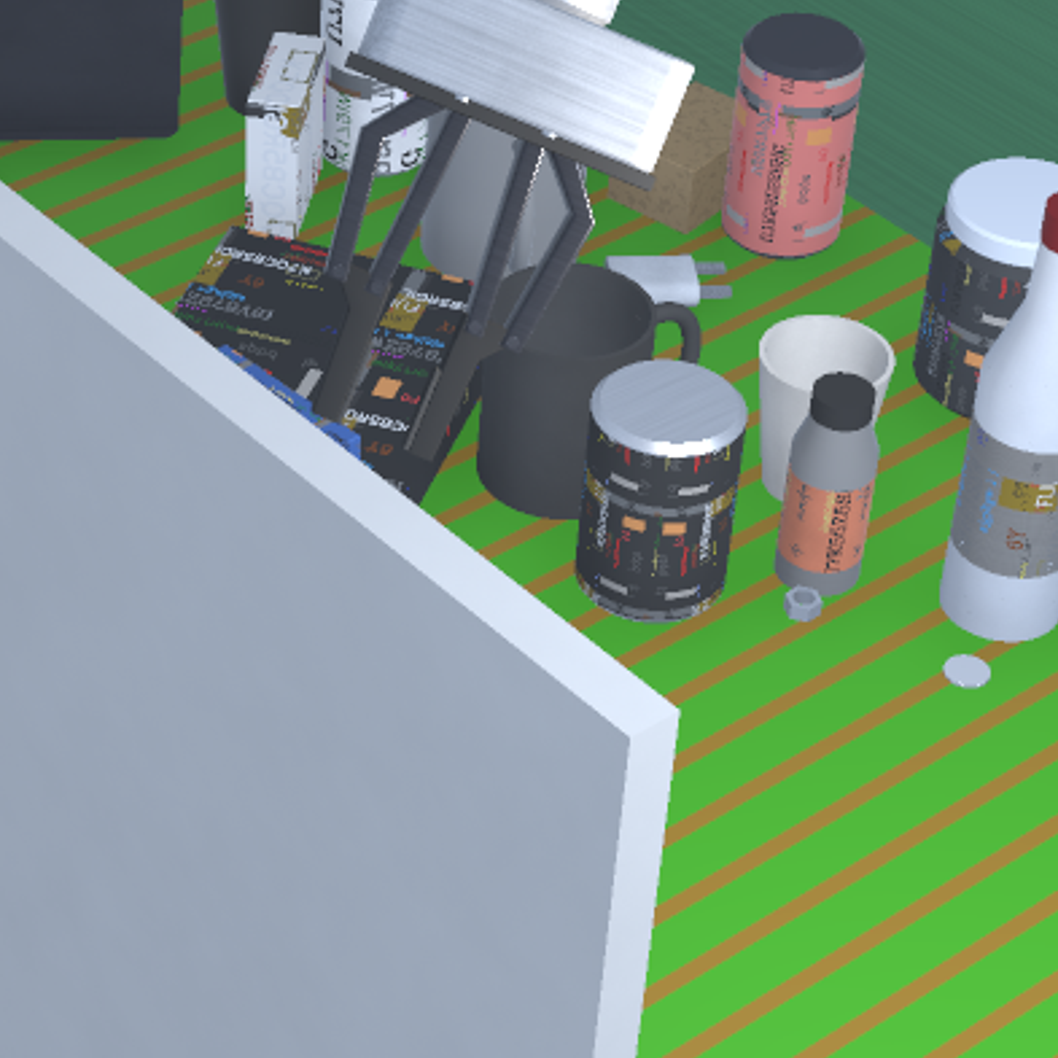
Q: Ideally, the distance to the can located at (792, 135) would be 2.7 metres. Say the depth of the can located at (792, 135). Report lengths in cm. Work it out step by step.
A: Actual size ≈ 6.5 cm
Endpoints: (733, 127), (853, 144)
Apparent size = sqrt((853 - 733)^2 + (144 - 127)^2) = 121 px
Focal length ≈ 3530 px
Depth = focal length * actual size / apparent size = 3530 * 6.5 / 121 = 189.6 cm
